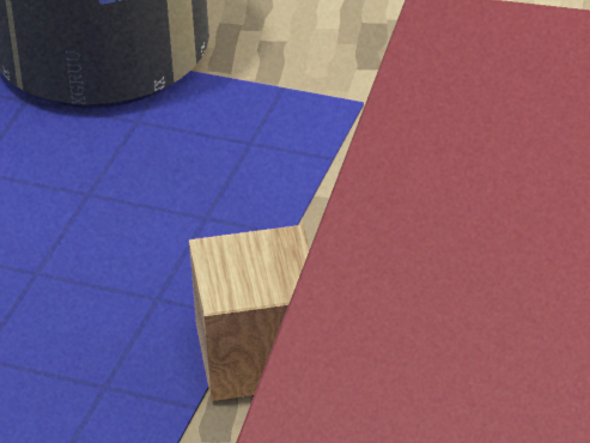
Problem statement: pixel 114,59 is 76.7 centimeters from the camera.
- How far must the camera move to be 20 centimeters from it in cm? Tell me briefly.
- It works out to 56.7 centimeters.
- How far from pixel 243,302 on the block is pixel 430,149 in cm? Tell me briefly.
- I get 8.2 centimeters.
